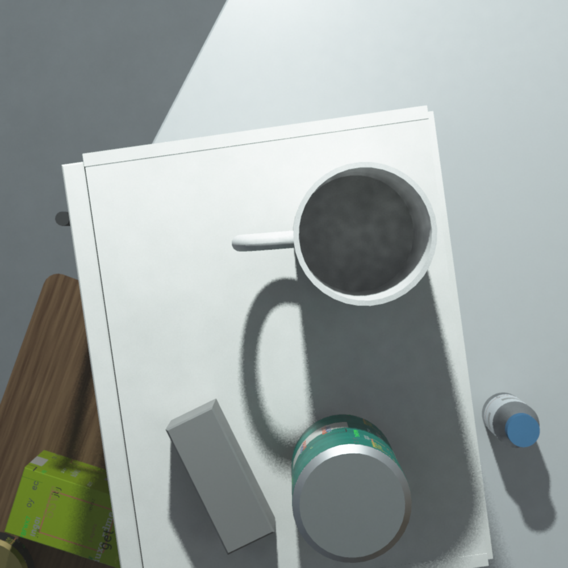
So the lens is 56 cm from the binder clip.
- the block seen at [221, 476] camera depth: 77 cm
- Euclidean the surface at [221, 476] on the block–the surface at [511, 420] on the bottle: 46 cm
